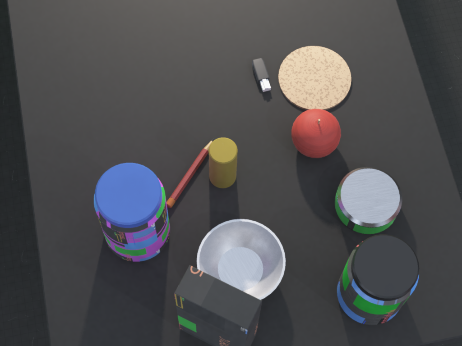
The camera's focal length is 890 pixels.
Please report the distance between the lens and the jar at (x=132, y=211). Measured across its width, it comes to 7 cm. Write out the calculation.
Actual size = 7.0 cm (given)
Edge pixels: (100, 223), (165, 201)
Size in the image = √((165 - 100)² + (223 - 201)²) = 69 px
Distance = focal length × actual size / size in the image = 890 × 7.0 / 69 = 90.3 cm
